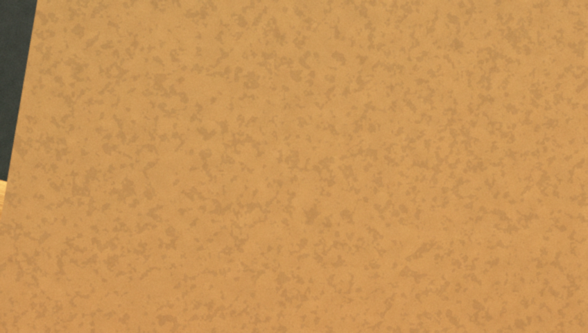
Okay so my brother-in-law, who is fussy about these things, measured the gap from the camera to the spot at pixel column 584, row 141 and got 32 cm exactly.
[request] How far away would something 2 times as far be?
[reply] 64 cm.
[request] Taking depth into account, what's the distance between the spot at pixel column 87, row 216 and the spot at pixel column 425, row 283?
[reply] Approx. 10 cm.
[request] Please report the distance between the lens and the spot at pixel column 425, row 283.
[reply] Approx. 32 cm.
